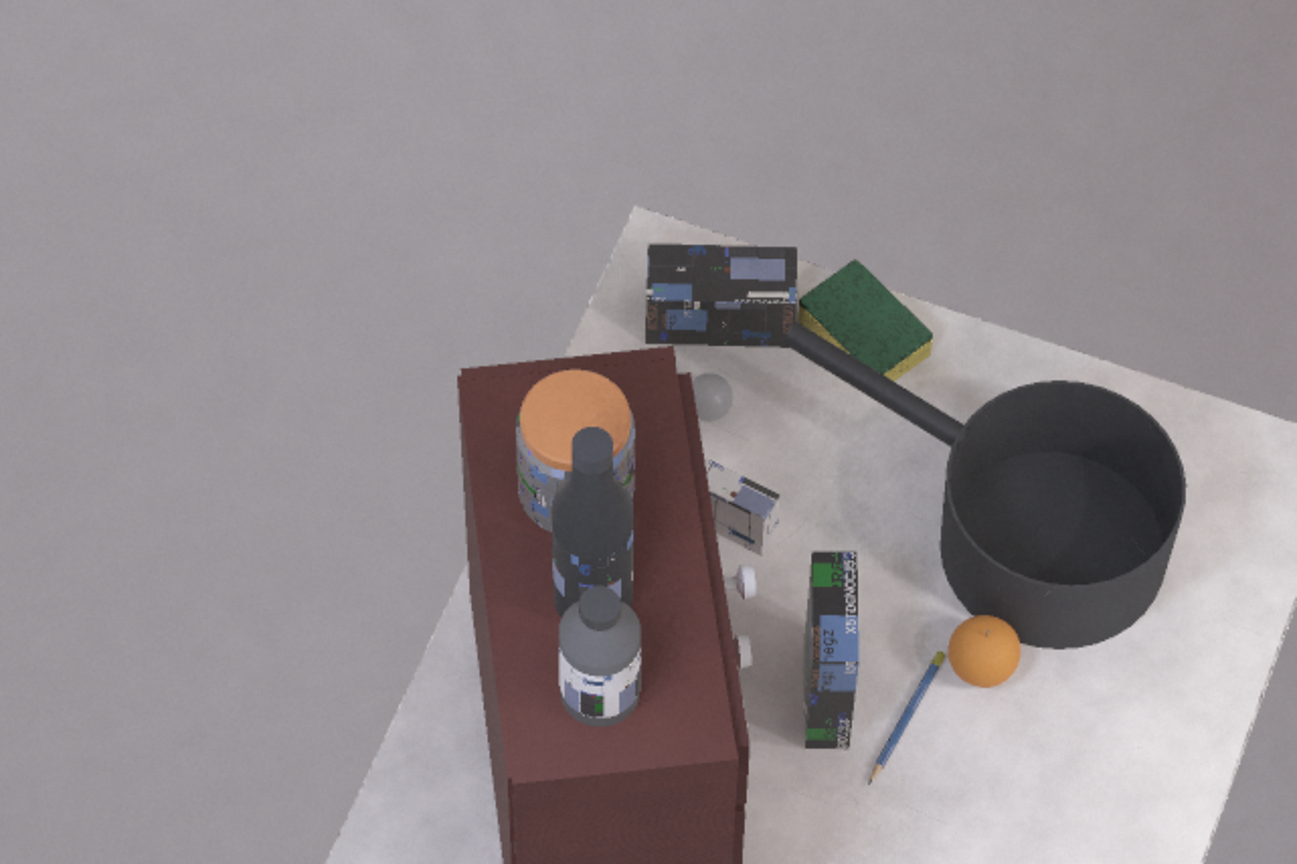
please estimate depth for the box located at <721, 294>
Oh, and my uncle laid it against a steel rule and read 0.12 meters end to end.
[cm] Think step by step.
Real size = 12.0 cm, as given
Edges: (646, 293), (796, 297)
Apparent size = √((796 − 646)² + (297 − 293)²) = 150 px
Focal length ≈ 4200 px
Depth = focal length × real size / apparent size = 4200 × 12.0 / 150 = 336.0 cm
